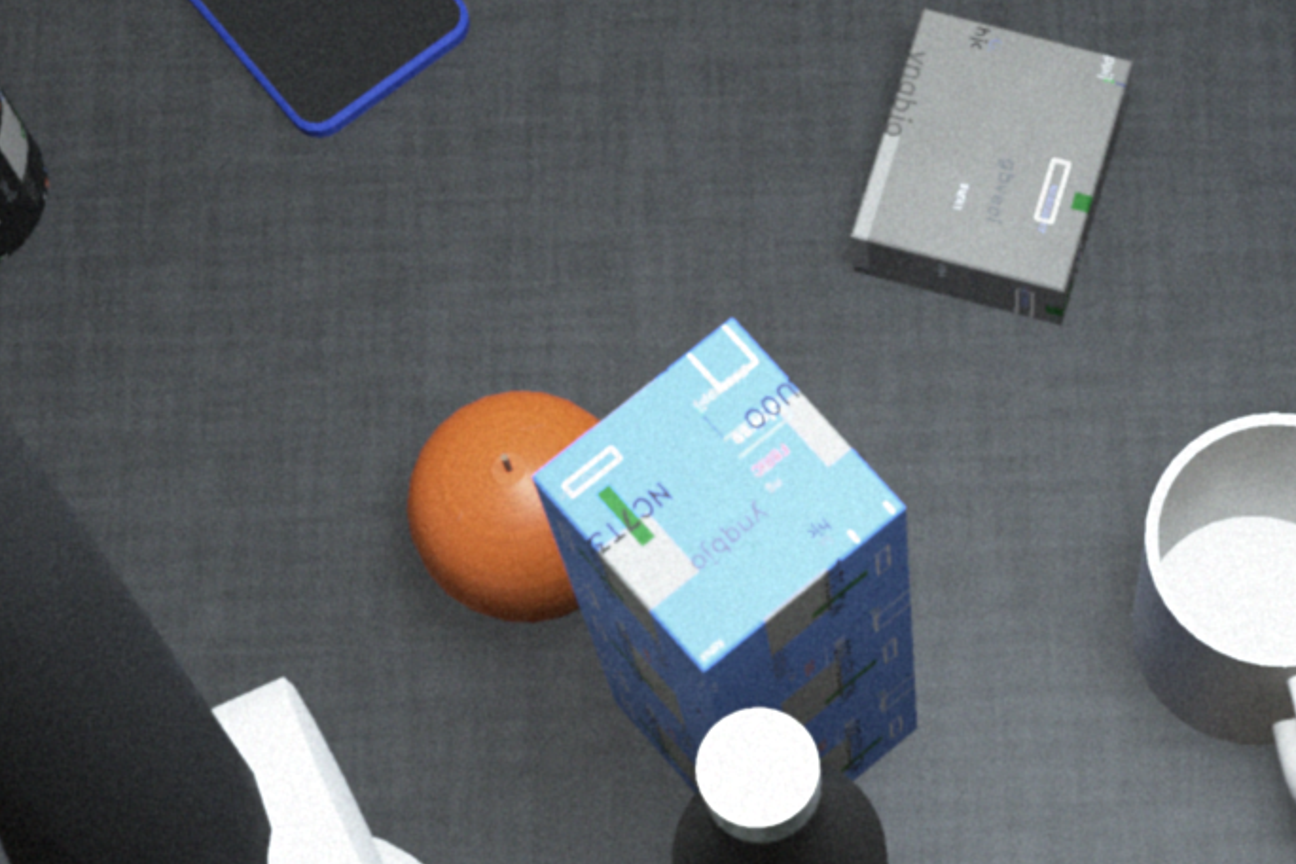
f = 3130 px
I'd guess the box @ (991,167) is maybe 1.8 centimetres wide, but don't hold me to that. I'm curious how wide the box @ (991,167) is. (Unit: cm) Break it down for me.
Depth ≈ 104.0 cm
Endpoints: (883, 134), (1097, 197)
Span in the image = √((1097 - 883)² + (197 - 134)²) = 223 px
True span = depth · span in the image / focal length = 104.0 · 223 / 3130 = 7.4 cm
